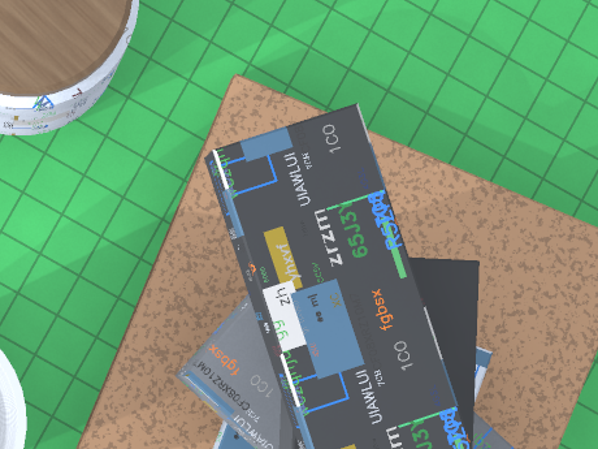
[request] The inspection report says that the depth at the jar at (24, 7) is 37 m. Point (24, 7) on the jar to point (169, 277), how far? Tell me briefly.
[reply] About 6.1 inches apart.
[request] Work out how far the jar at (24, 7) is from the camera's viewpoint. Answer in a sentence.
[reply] Roughly 36.7 inches. The 37 m figure must have the wrong number or unit.
